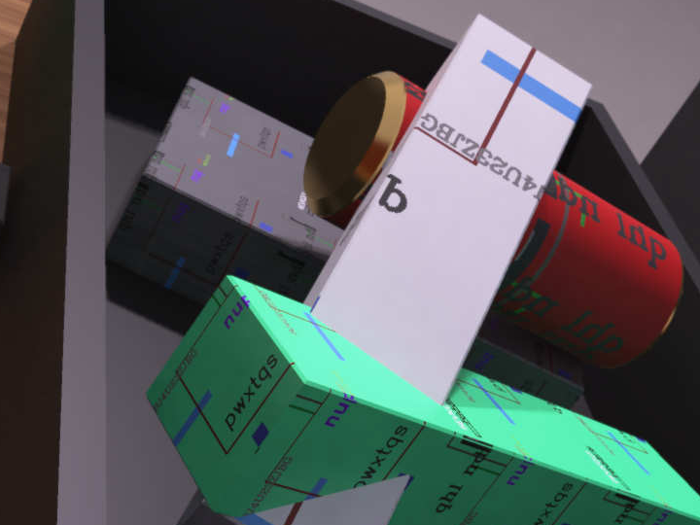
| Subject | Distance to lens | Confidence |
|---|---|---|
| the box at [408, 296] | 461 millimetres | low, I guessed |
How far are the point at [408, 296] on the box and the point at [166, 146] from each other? 146 millimetres
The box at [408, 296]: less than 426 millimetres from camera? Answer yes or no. yes
